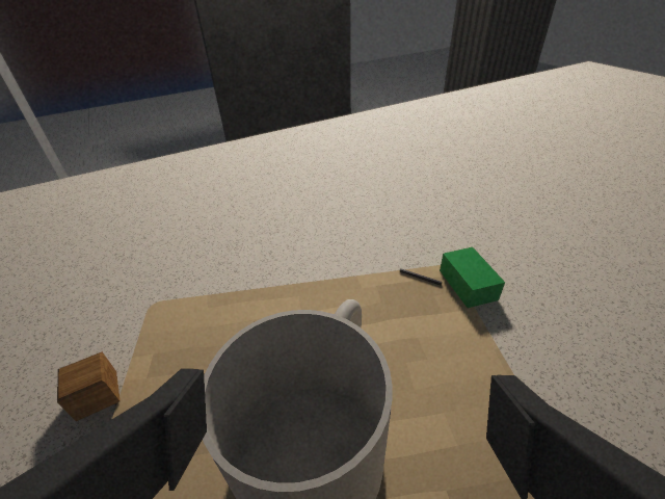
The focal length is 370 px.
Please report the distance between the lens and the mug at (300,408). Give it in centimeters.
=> About 24.8 cm
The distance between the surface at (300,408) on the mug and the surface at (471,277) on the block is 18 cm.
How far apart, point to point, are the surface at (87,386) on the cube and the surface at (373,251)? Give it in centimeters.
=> About 26.8 cm
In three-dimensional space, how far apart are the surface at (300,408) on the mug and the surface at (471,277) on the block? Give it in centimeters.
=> 18 cm
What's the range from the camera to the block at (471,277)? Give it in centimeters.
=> About 32.3 cm
